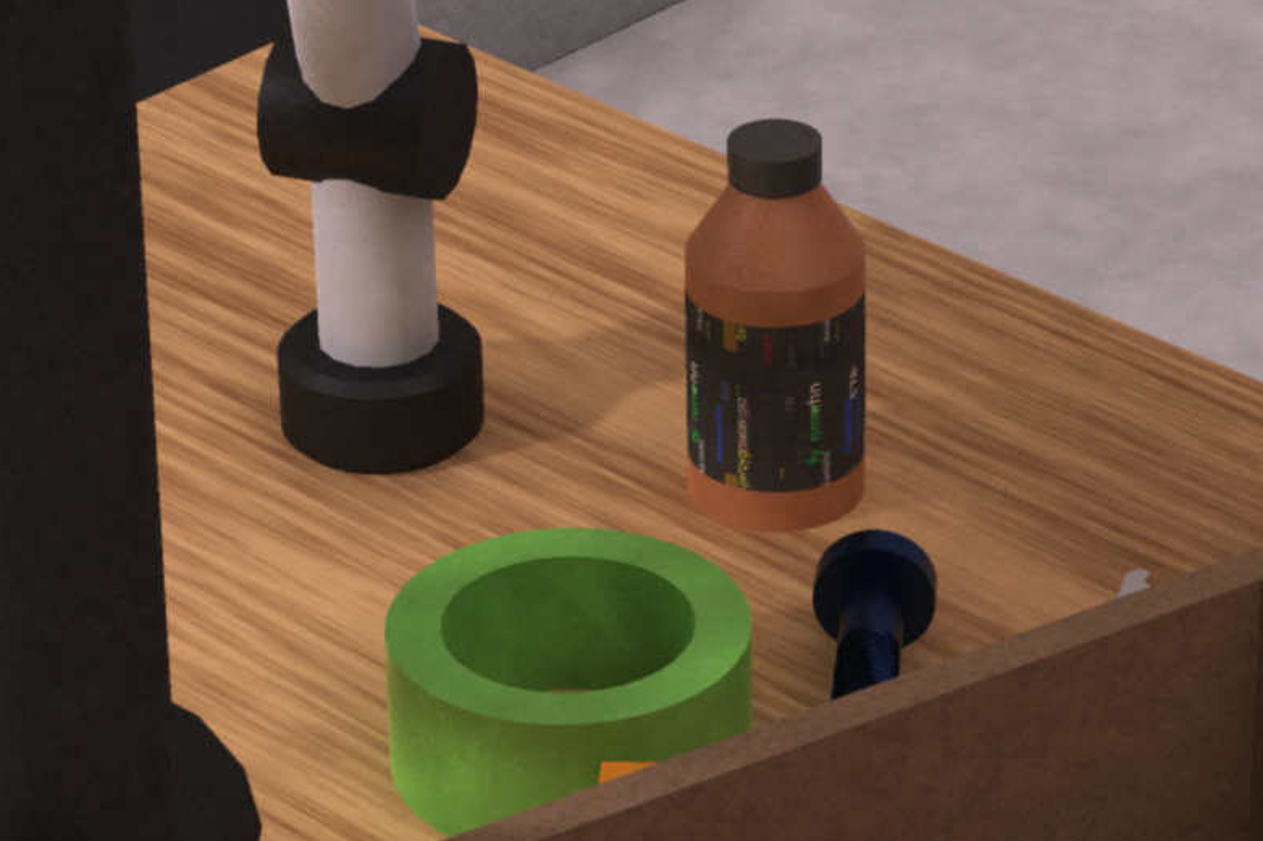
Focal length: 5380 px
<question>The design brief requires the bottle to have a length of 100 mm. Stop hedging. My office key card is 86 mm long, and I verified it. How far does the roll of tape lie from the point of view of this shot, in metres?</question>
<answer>Approx. 1.65 m</answer>
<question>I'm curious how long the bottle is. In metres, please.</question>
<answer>Approx. 0.13 m</answer>
